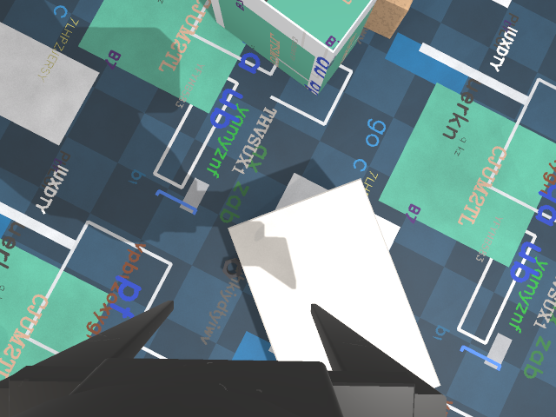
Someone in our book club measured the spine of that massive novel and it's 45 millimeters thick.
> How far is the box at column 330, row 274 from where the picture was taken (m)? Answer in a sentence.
The box at column 330, row 274 sits 0.178 m from the camera.
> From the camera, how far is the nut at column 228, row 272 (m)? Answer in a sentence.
Relative to the camera, the nut at column 228, row 272 sits at a depth of 0.232 m.
